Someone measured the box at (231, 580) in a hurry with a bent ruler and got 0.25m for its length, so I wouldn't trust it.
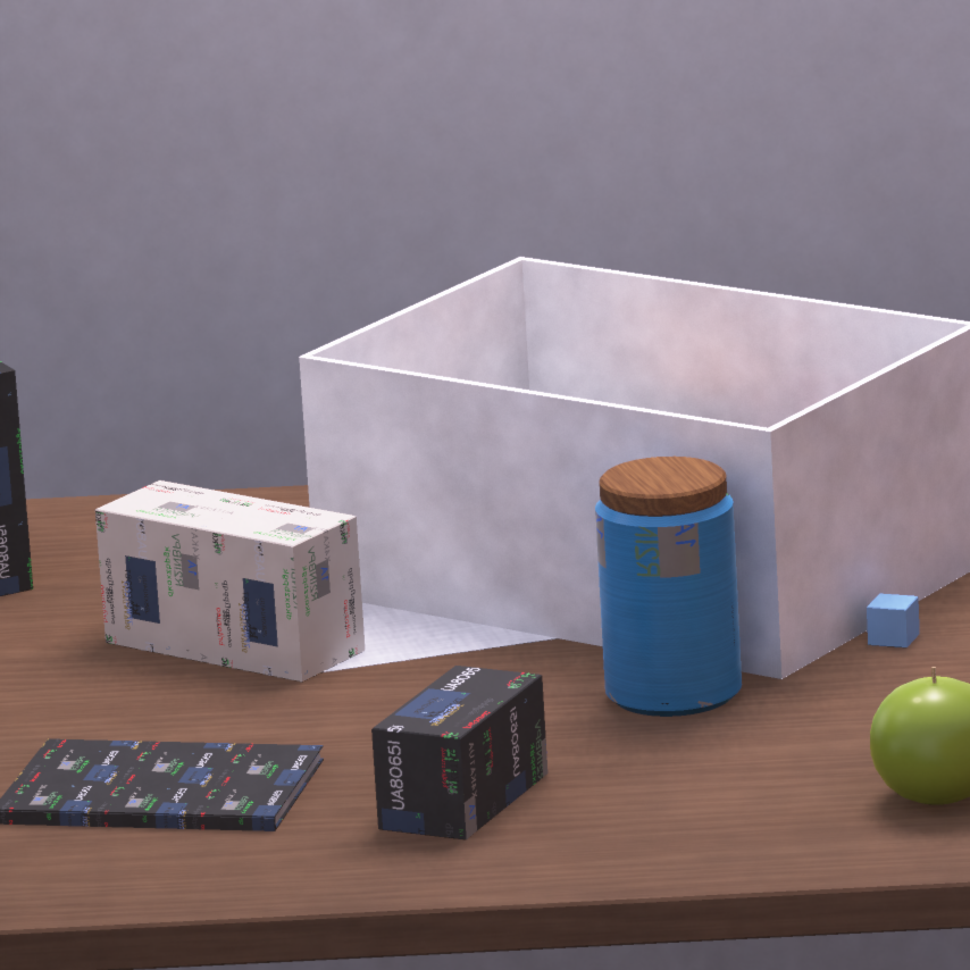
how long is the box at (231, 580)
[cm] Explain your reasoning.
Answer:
Distance from the camera ~ 437.7 cm
Opposite edges: (98, 557), (361, 605)
Apparent span = sqrt((361 - 98)**2 + (605 - 557)**2) = 267 px
Focal length ~ 6580 px
Actual span = distance from the camera * apparent span / focal length = 437.7 * 267 / 6580 = 17.8 cm
